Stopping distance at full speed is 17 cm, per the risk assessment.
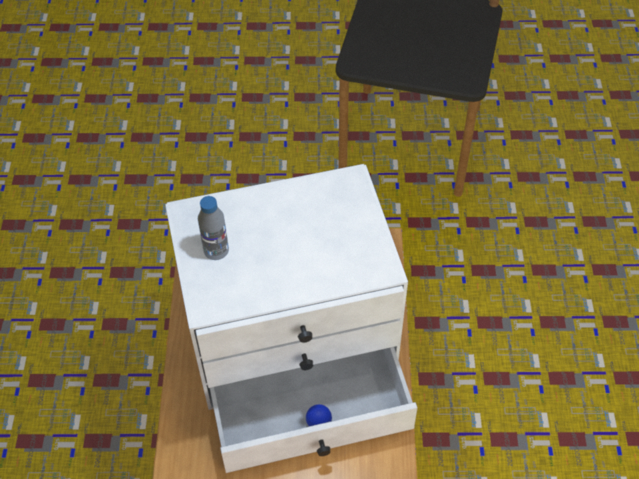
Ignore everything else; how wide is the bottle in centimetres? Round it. 4
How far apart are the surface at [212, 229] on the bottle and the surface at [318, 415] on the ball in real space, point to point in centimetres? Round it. 45
